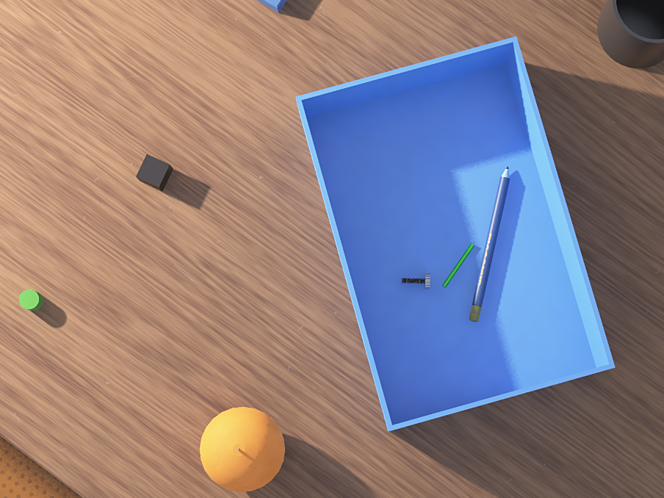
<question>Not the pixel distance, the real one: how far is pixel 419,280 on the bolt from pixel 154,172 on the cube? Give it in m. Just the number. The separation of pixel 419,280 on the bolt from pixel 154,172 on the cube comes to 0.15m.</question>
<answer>0.15</answer>
